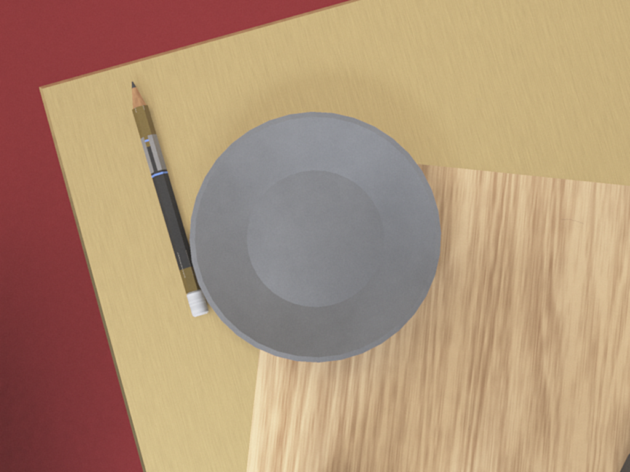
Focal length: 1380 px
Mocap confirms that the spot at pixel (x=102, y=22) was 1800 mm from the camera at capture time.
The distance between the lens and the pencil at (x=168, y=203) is 878 mm.
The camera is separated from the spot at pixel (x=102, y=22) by 1800 mm.
